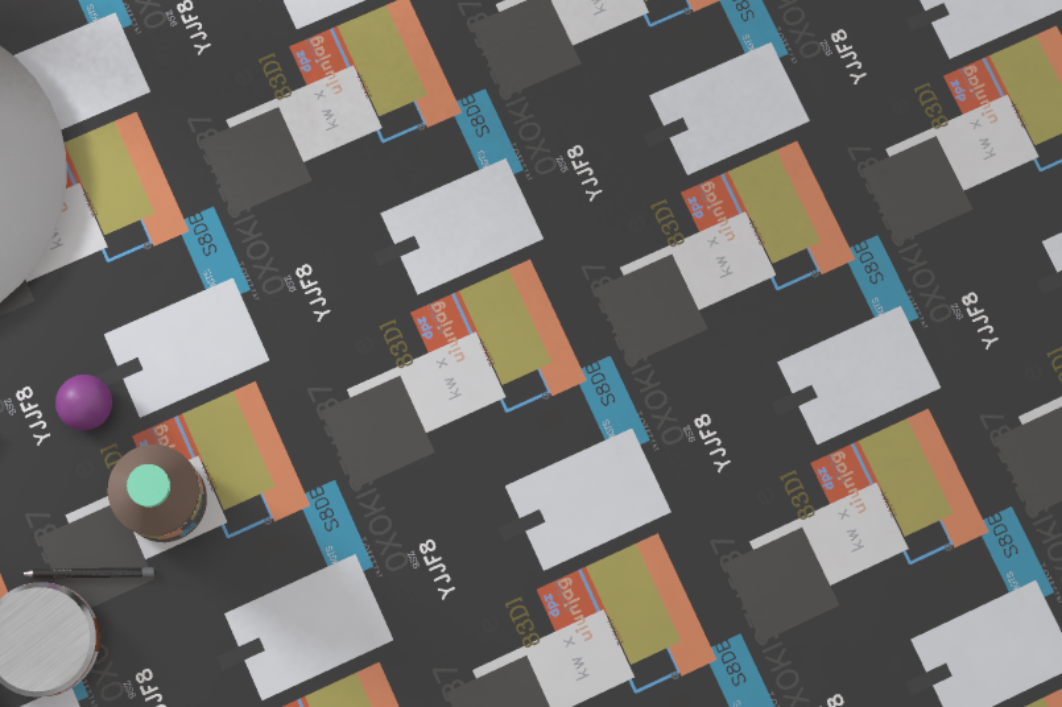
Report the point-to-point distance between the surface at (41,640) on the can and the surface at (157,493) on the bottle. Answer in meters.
About 0.17 meters.

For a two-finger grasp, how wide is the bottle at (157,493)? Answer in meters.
About 0.07 meters.

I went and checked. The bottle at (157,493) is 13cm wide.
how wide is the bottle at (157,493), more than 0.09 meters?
Yes.

